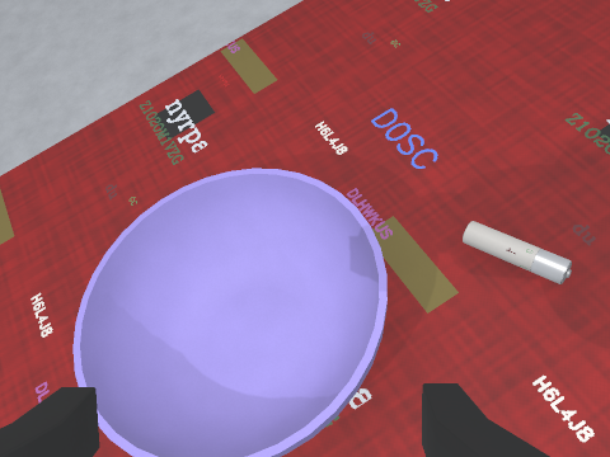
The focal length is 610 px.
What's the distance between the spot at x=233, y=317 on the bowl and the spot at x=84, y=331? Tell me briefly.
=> I get 6.3 centimetres.
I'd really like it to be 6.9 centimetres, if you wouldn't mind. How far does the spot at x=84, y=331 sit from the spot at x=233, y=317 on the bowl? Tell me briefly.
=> I get 6.3 centimetres.
